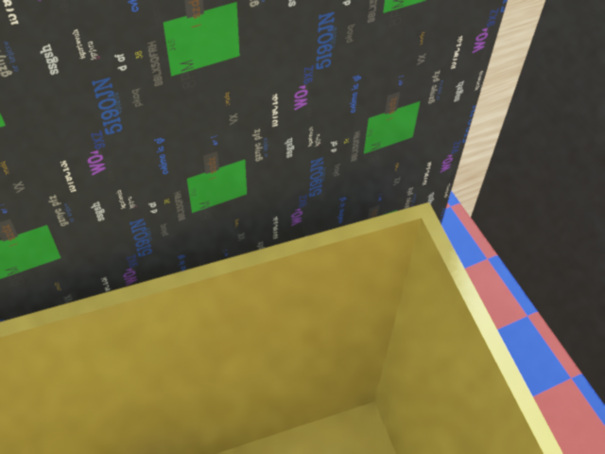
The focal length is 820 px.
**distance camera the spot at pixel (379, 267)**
30.2cm

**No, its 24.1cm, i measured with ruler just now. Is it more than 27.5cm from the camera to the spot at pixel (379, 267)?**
No

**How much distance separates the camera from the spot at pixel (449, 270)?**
21.6cm

